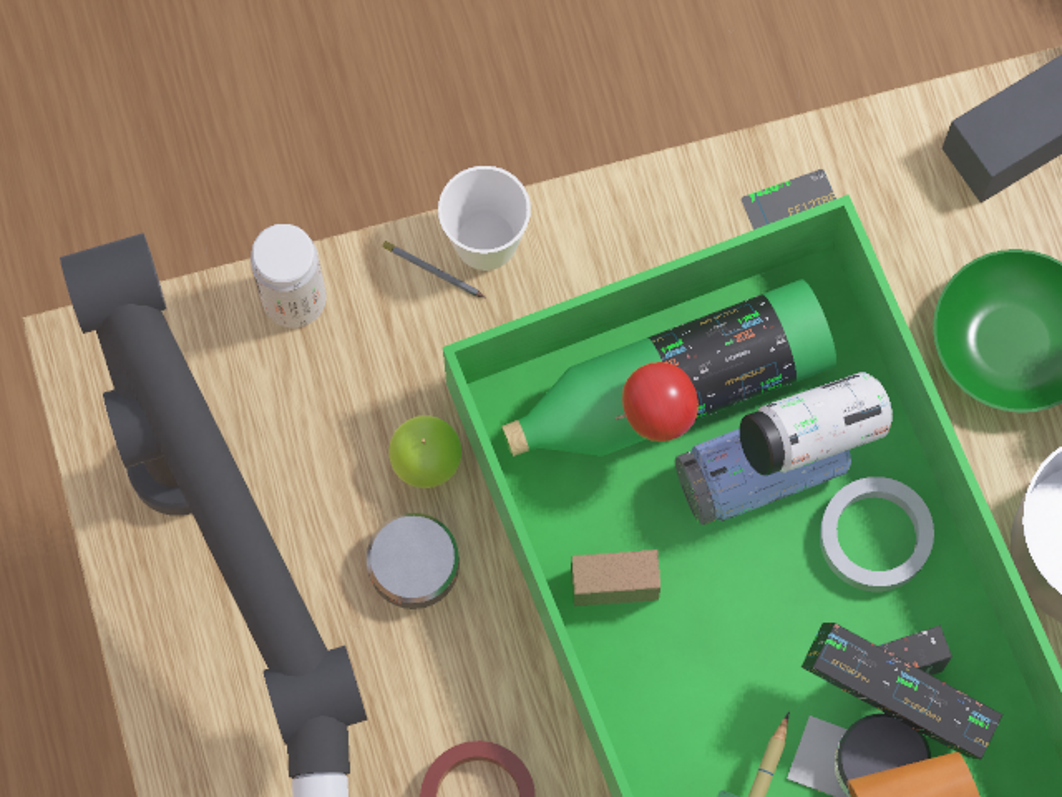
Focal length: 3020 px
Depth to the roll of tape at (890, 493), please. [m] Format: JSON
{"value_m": 2.8}

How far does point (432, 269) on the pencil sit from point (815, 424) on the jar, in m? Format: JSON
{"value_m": 0.42}

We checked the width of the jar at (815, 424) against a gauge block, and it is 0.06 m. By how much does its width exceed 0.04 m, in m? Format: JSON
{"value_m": 0.02}

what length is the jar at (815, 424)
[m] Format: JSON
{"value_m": 0.14}

